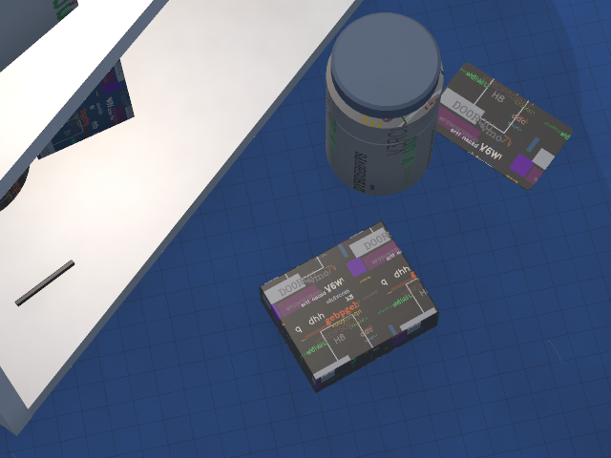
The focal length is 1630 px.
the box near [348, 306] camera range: 39.2 in
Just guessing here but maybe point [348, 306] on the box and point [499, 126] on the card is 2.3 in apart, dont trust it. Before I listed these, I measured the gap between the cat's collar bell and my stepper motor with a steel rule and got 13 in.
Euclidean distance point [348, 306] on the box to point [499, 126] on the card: 6.7 in
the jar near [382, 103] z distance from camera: 36.8 in
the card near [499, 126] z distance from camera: 42.1 in
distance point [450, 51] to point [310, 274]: 7.7 in
